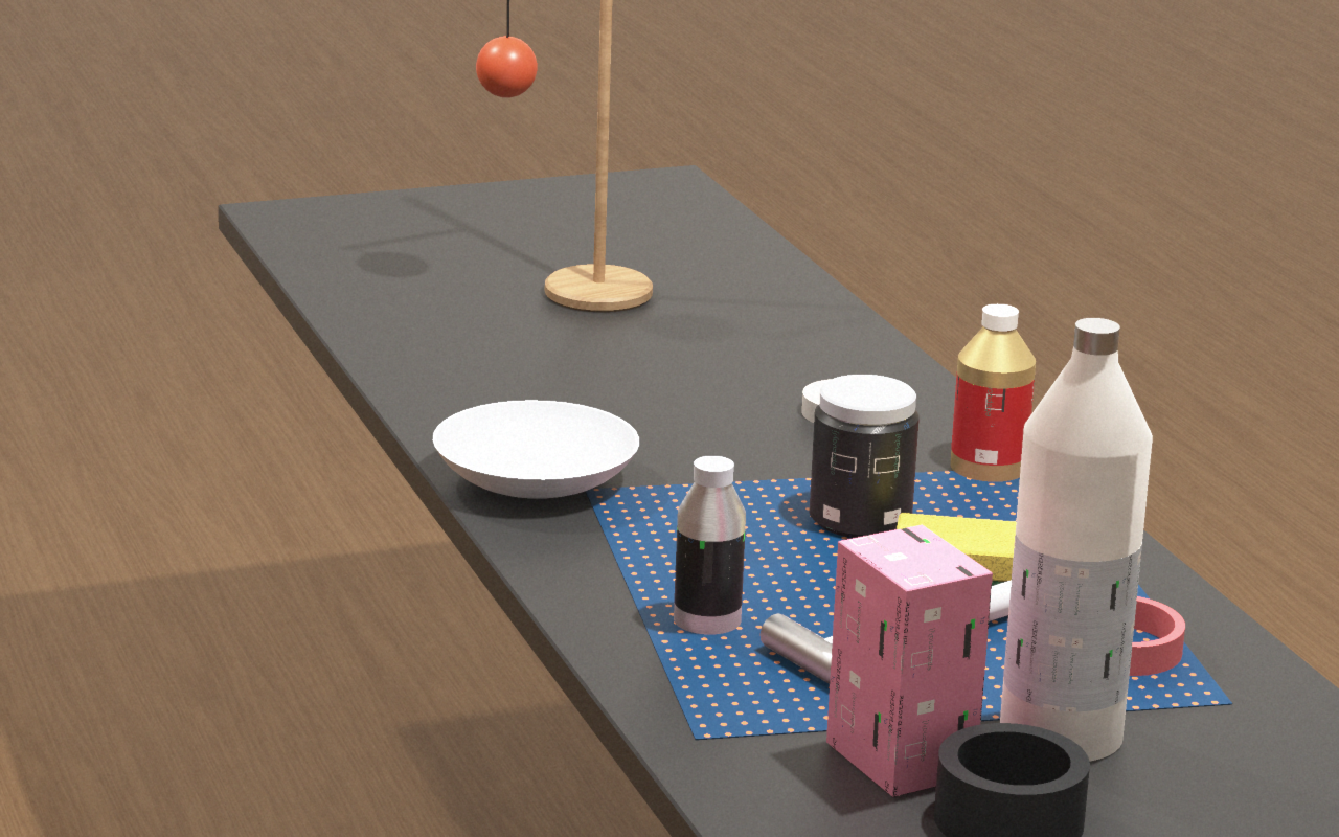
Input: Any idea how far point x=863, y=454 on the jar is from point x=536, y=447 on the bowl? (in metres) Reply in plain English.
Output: Just about 0.32 m.
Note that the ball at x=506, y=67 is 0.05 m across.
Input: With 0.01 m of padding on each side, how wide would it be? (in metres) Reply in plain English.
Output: It works out to 0.07 m.
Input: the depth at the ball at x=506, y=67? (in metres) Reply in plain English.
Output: Depth: 2.66 m.
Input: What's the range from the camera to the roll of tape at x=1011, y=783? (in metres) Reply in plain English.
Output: It's 1.98 m away.
